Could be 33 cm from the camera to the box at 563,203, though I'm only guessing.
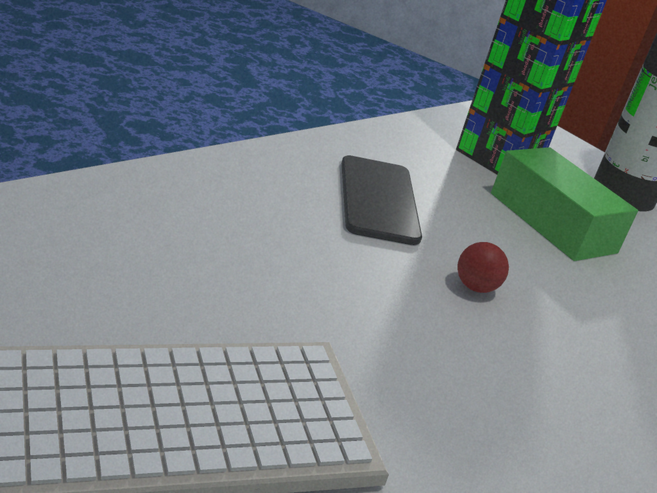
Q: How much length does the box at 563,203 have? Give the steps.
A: Distance ≈ 93.6 cm
Edge pixels: (502, 161), (621, 246)
Size in the image = √((621 − 502)² + (246 − 161)²) = 146 px
Focal length ≈ 900 px
Real size = distance × size in the image ÷ focal length = 93.6 × 146 ÷ 900 = 15.2 cm
